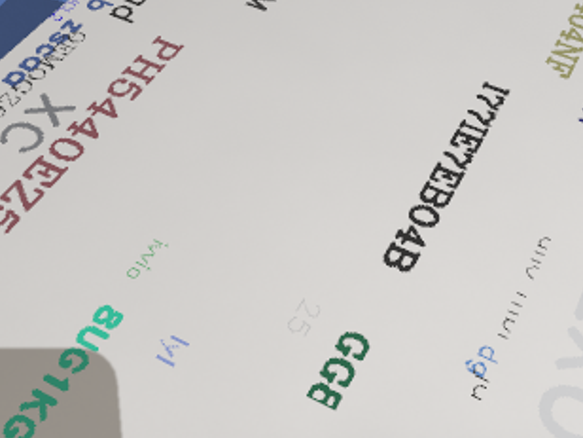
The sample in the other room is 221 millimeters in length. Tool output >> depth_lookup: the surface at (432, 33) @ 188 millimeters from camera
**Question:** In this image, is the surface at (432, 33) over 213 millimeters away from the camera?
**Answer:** No

